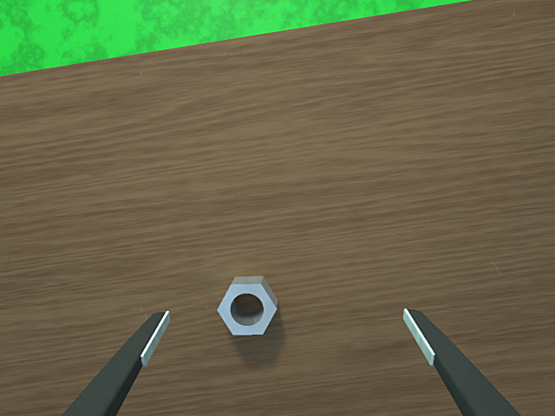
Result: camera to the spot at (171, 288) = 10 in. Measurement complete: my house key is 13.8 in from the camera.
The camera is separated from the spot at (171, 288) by 10 in.
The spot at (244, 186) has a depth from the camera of 9.7 in.
